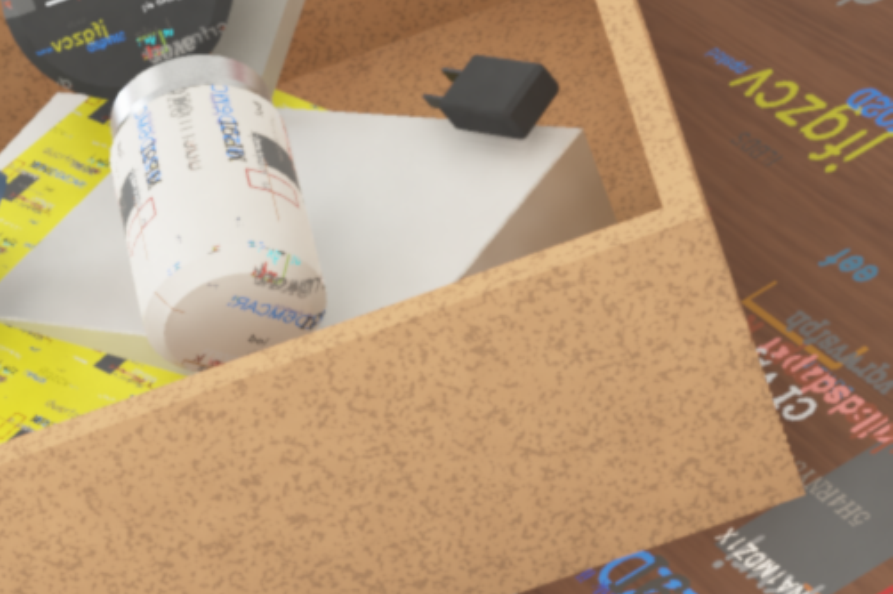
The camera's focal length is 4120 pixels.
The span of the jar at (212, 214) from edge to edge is 0.06m.
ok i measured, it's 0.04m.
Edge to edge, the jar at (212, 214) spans 0.04m.
